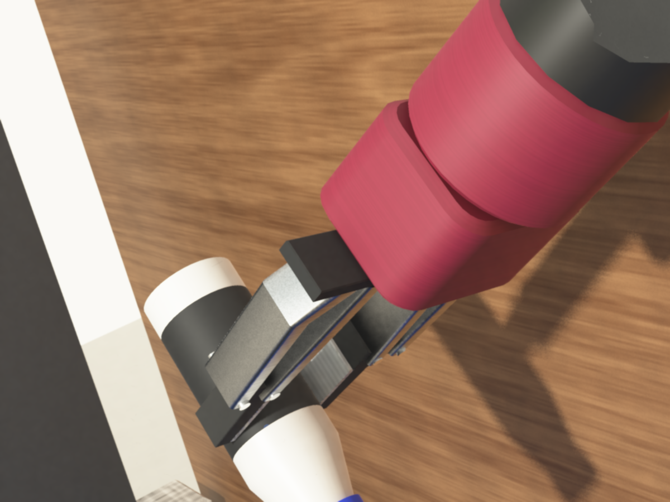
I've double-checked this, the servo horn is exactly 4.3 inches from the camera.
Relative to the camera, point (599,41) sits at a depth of 14.3 inches.
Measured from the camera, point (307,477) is 20 inches away.
